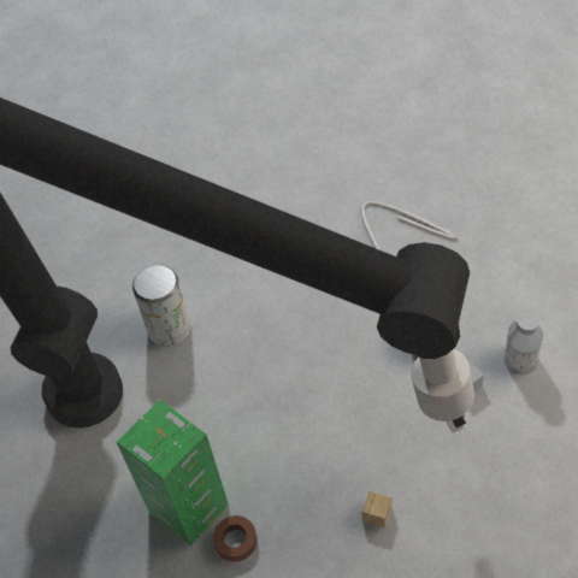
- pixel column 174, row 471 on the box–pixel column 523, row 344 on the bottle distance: 52 cm
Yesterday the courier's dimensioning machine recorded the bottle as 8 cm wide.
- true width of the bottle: 8 cm
